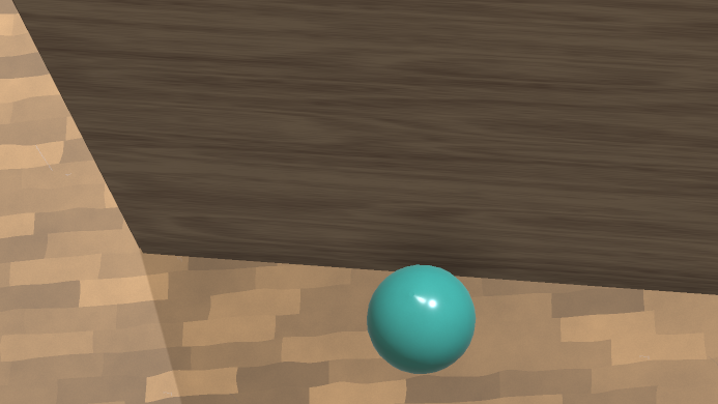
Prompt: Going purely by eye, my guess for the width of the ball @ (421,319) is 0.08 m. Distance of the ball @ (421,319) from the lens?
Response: Roughly 1.98 m.

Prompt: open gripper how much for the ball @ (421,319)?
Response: Roughly 0.07 m.

